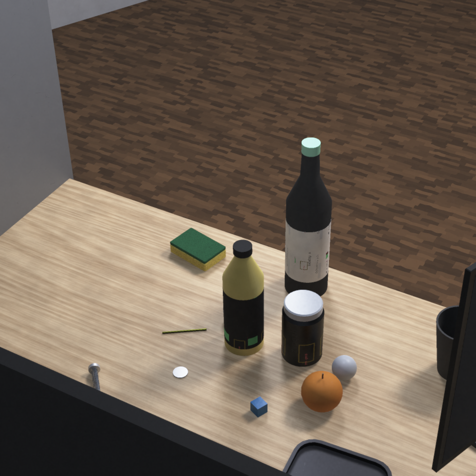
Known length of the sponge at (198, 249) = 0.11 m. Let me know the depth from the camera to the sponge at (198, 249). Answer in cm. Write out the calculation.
Actual span = 11.0 cm (from the question)
Opposite edges: (177, 237), (219, 261)
Span in the image = sqrt((219 - 177)**2 + (261 - 237)**2) = 48 px
Focal length ~ 990 px
Depth = focal length * actual span / span in the image = 990 * 11.0 / 48 = 226.9 cm
